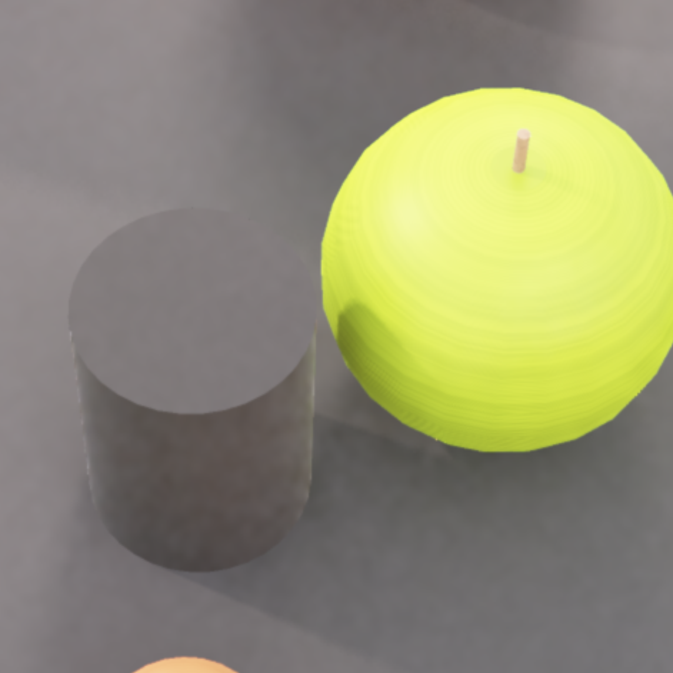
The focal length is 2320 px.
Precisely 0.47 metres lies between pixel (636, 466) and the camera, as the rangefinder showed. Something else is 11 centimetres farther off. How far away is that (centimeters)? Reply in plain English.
That comes to 58 centimetres.

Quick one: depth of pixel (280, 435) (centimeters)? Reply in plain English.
That's 42.4 centimetres.

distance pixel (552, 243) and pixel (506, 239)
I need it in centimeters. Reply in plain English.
It comes to 0.8 centimetres.

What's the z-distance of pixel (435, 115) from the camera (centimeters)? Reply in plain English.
It's 44.2 centimetres away.

